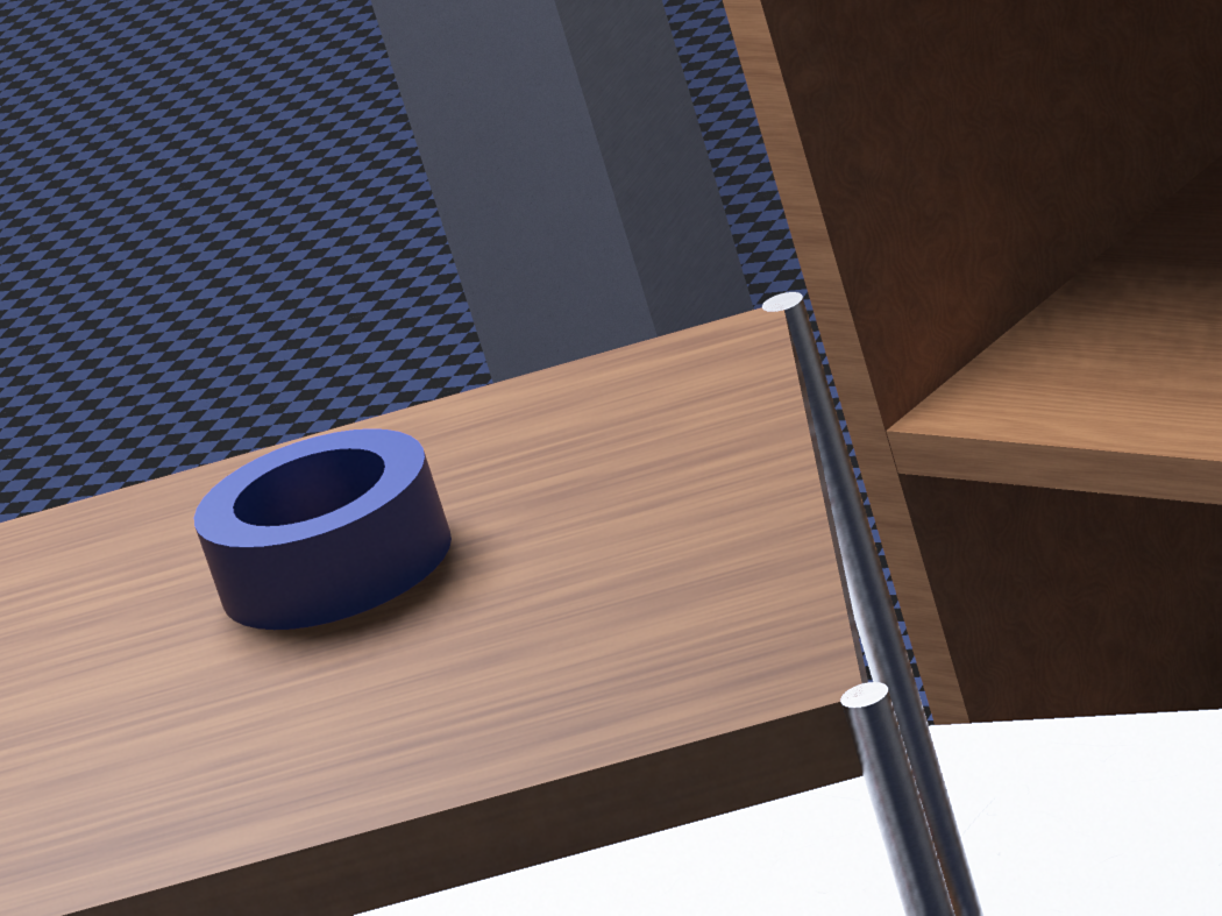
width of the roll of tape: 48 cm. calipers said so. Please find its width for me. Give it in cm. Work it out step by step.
48 cm can't be right, so I'll go by the picture.
Distance ≈ 111.9 cm
Edge pixels: (209, 567), (437, 491)
Apparent size = √((437 − 209)² + (567 − 491)²) = 240 px
Focal length ≈ 5610 px
True size = distance × apparent size / focal length = 111.9 × 240 / 5610 = 4.8 cm
